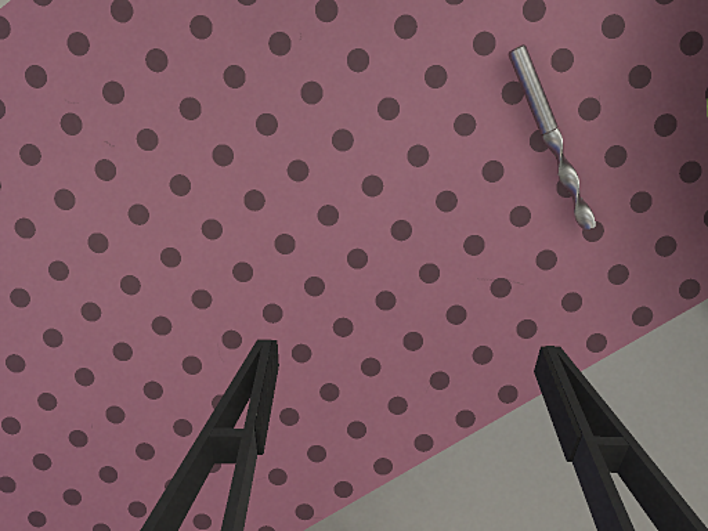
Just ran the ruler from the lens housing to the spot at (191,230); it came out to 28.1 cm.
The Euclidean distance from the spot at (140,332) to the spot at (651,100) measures 28 cm.
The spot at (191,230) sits 28.1 cm from the camera.
